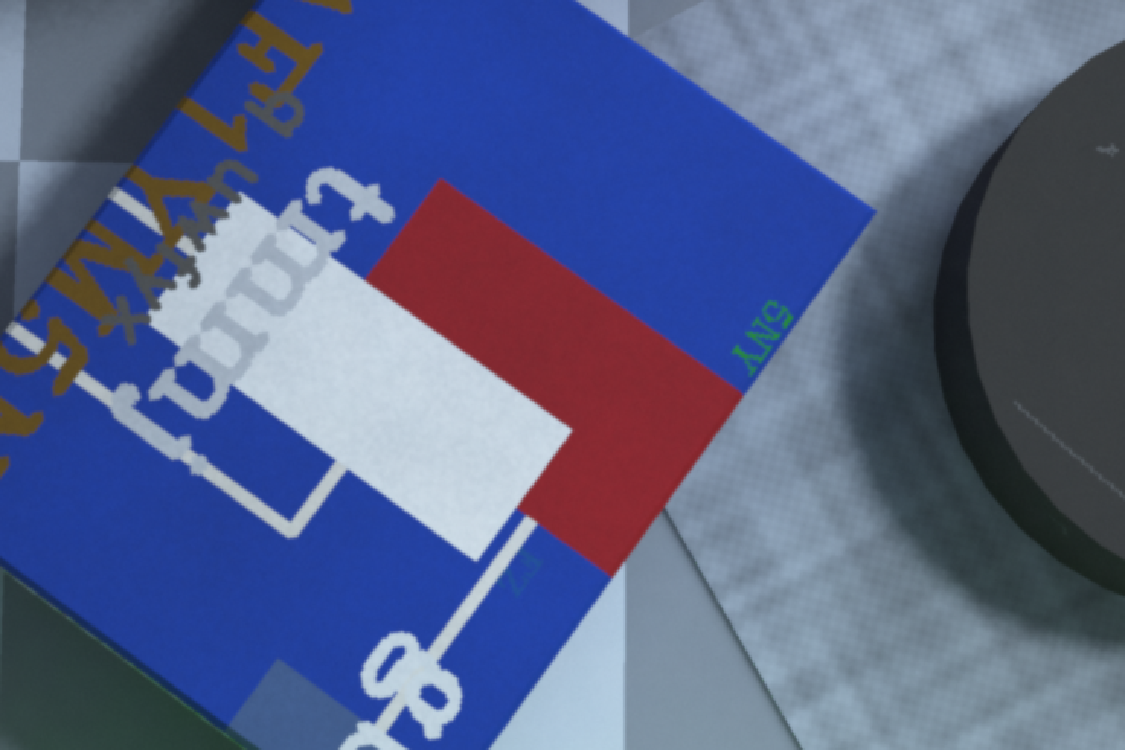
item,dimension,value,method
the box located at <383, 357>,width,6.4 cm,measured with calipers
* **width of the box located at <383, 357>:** 6.4 cm.
